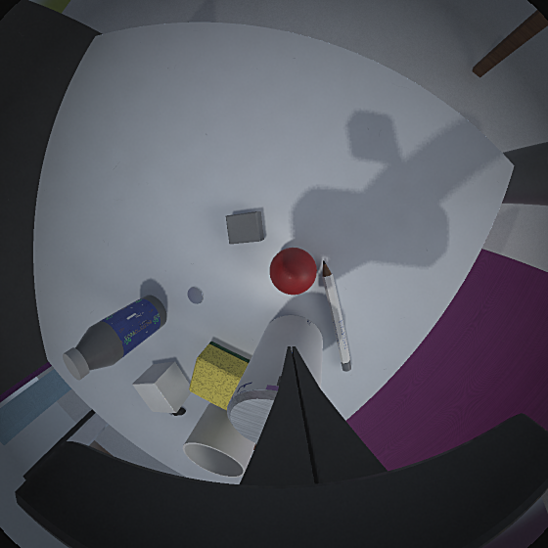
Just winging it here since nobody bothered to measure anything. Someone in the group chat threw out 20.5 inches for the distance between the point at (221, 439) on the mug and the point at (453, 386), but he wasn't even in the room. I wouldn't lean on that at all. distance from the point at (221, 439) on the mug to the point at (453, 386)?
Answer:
Approximately 22.3 inches
